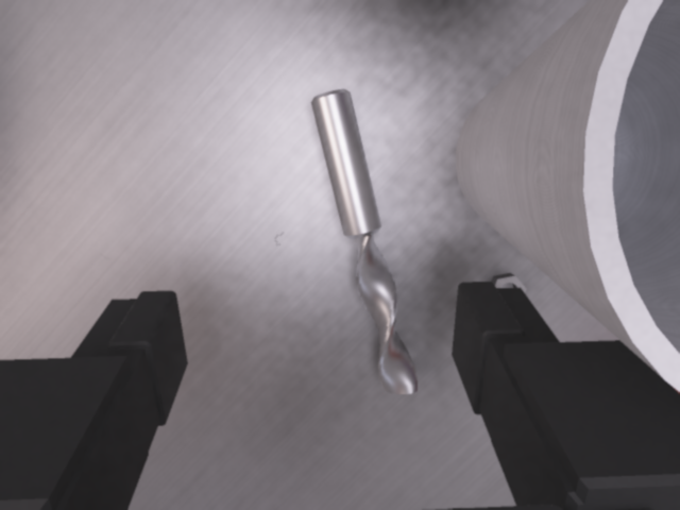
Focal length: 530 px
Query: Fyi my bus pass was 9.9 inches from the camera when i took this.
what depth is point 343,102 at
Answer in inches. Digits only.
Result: 5.8
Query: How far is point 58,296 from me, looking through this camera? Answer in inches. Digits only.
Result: 6.6
